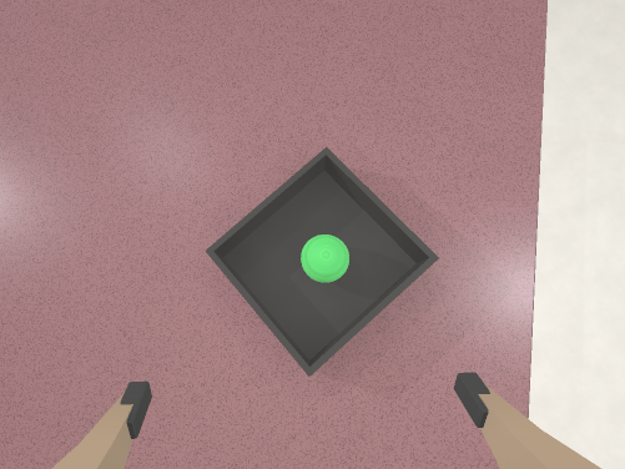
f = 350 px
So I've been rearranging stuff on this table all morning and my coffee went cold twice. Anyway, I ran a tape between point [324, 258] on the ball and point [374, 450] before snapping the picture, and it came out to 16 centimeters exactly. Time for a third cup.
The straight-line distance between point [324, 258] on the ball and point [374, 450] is 16 centimeters.
